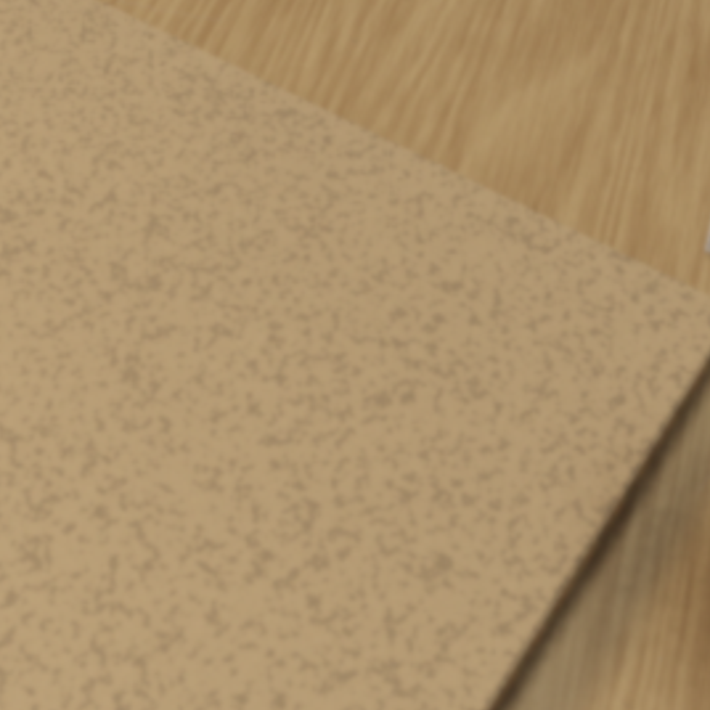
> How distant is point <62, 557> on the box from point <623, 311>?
10.7 centimeters
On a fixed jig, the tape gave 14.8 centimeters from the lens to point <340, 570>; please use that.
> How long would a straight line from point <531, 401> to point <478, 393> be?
0.8 centimeters
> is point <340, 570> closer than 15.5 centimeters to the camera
yes
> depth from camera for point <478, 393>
16.7 centimeters
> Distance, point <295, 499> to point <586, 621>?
5.1 centimeters
